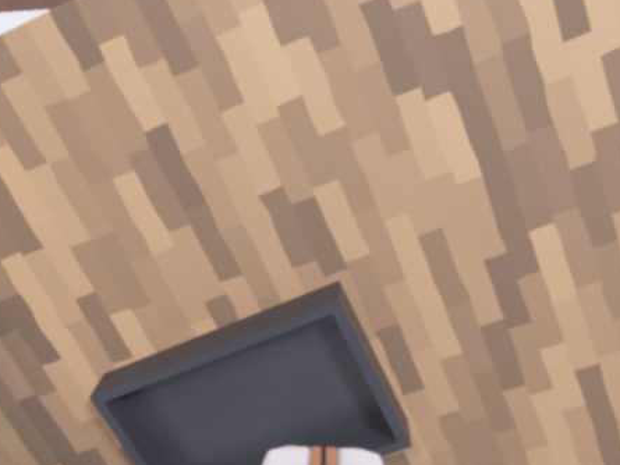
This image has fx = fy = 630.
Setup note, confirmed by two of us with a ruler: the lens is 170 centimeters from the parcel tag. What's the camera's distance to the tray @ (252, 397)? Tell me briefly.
46 centimeters.
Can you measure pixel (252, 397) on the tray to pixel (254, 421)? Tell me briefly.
It's about 2 centimeters.
